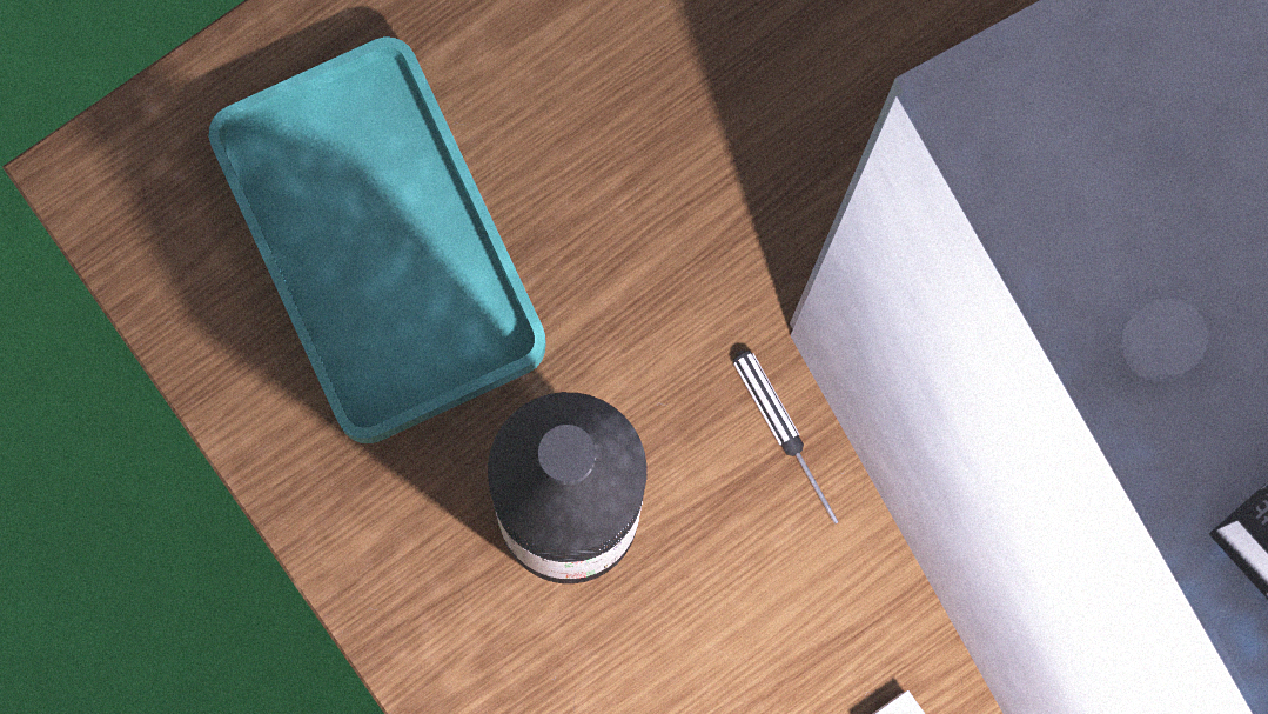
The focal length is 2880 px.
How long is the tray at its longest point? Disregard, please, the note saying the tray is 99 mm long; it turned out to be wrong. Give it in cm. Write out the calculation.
Depth ≈ 181.1 cm
Endpoints: (301, 73), (455, 406)
Size in the image = sqrt((455 - 301)^2 + (406 - 73)^2) = 367 px
True size = depth * size in the image / focal length = 181.1 * 367 / 2880 = 23.1 cm
